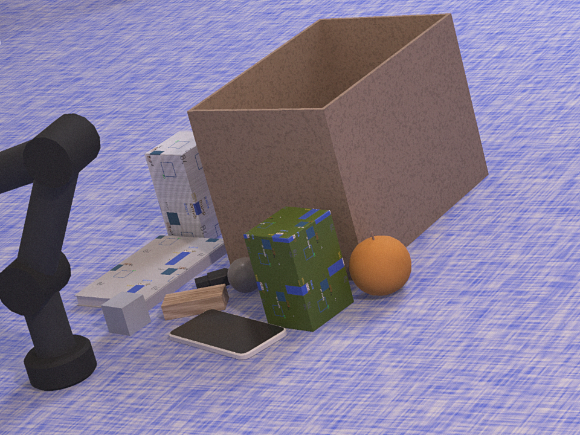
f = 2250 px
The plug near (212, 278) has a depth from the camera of 2.74 metres.
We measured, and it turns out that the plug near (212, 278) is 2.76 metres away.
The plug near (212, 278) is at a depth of 2.76 metres.
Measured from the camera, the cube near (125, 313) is 2.69 metres away.
